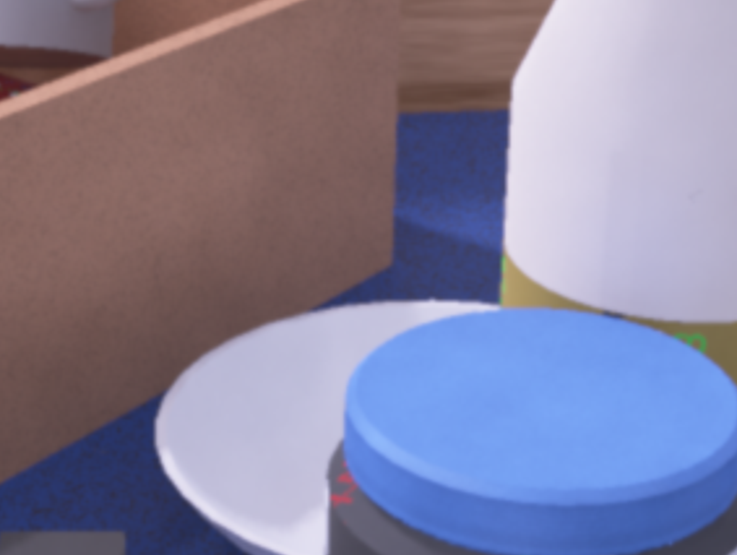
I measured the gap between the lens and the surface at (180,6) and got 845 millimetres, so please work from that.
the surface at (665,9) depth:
442 millimetres
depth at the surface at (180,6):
845 millimetres
